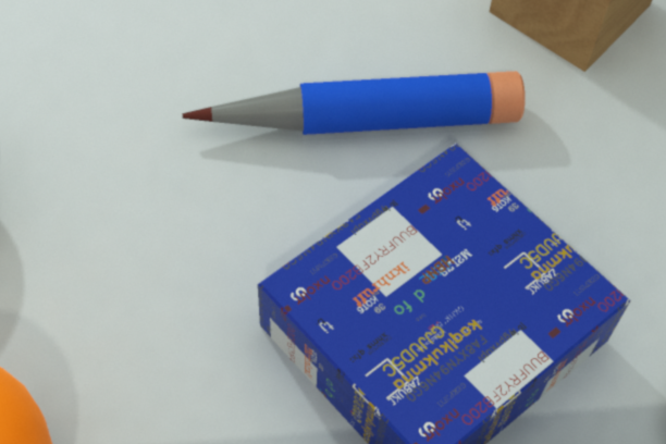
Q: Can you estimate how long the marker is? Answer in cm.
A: 12
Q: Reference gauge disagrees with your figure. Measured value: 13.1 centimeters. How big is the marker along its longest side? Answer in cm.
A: 13.1
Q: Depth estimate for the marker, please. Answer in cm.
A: 40.8
